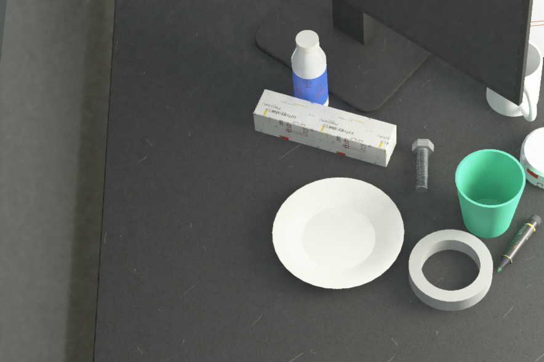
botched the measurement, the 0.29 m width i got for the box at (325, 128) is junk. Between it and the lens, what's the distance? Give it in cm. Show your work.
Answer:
Real size ≈ 5.6 cm
Edges: (319, 147), (330, 107)
Apparent size = √((330 − 319)² + (147 − 107)²) = 41 px
Focal length ≈ 1690 px
Depth = focal length × real size ÷ apparent size = 1690 × 5.6 ÷ 41 = 230.8 cm
